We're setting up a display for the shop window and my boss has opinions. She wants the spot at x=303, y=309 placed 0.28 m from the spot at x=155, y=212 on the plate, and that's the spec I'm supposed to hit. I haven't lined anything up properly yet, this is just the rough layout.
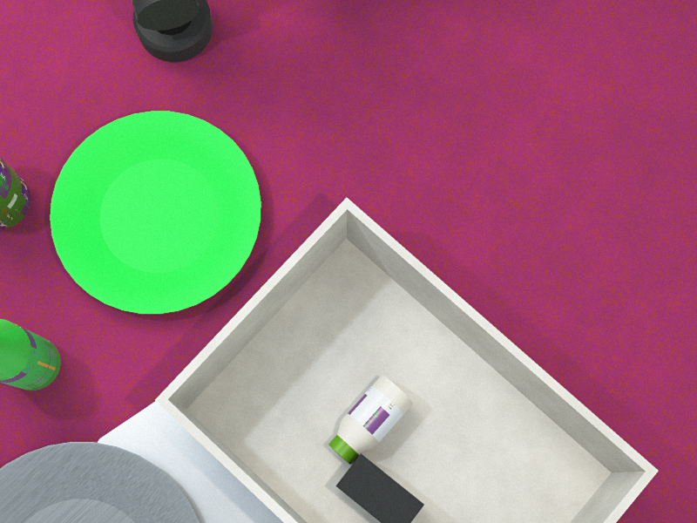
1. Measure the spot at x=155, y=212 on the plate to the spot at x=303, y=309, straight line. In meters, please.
0.191 m
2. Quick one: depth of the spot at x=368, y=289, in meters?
1.051 m
